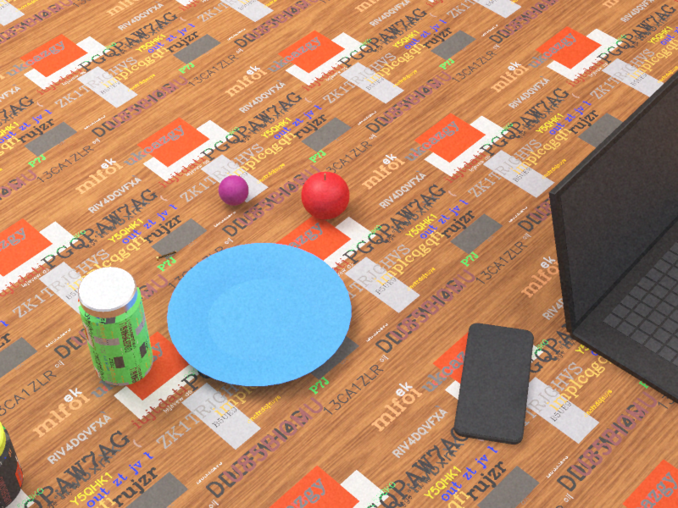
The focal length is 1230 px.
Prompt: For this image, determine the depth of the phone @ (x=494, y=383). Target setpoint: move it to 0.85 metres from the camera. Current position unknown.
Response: 1.42 metres

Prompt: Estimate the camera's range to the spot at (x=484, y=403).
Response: 1.4 metres

